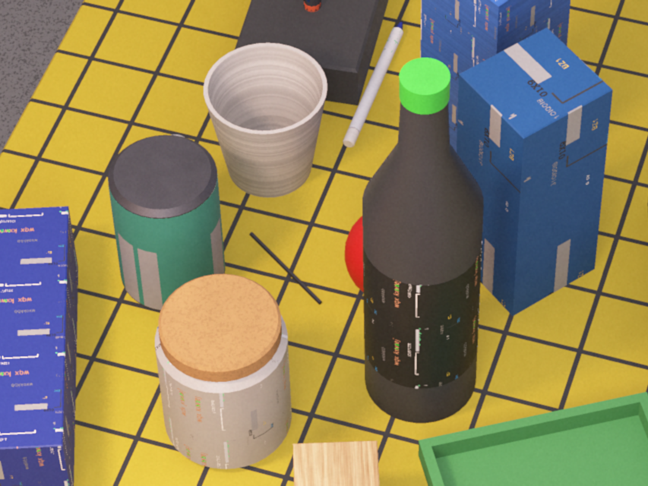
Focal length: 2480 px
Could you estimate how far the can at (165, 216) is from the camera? 1.65 m
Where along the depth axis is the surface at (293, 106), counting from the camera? 1.81 m
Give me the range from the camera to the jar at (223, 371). 1.56 m
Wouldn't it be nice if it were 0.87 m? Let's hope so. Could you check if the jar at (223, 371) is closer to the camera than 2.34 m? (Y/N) Y
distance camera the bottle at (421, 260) 1.53 m
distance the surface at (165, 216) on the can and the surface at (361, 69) 0.26 m
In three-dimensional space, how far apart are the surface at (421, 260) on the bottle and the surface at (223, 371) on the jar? 0.15 m
